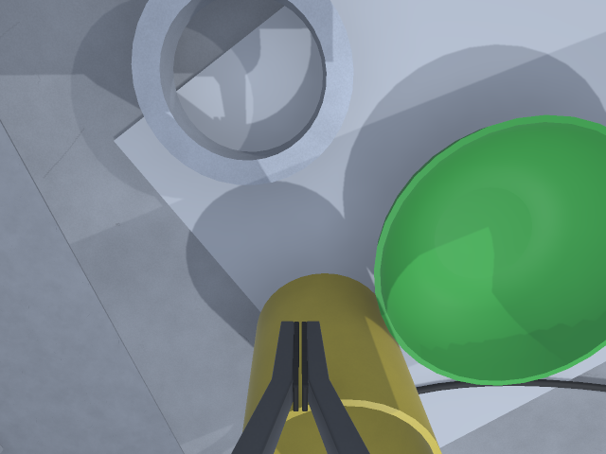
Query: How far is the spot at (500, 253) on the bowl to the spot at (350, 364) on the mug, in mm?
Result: 128
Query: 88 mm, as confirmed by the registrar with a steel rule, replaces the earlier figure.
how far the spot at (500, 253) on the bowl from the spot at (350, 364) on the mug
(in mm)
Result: 88
